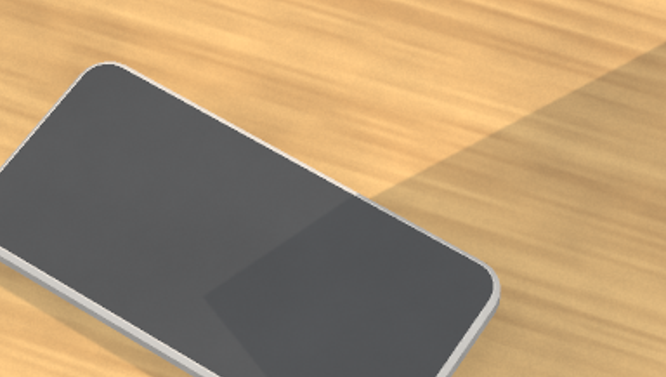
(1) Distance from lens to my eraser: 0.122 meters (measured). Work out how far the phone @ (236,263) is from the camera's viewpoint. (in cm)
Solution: The phone @ (236,263) is at a depth of 62.6 centimetres.
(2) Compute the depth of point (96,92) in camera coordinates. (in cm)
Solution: The range from the camera to point (96,92) is 65.9 centimetres.
